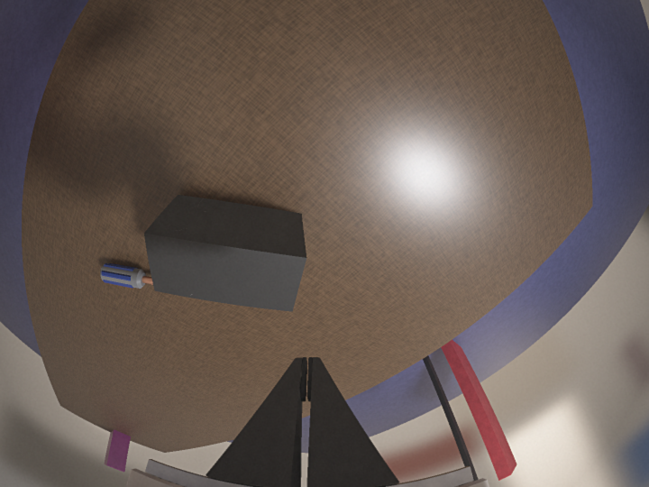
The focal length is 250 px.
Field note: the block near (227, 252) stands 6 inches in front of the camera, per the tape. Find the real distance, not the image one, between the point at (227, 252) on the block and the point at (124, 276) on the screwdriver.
about 6 inches

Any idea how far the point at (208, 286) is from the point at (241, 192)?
about 3 inches

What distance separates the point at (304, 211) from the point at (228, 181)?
about 3 inches

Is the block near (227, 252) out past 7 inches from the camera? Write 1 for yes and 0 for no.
0

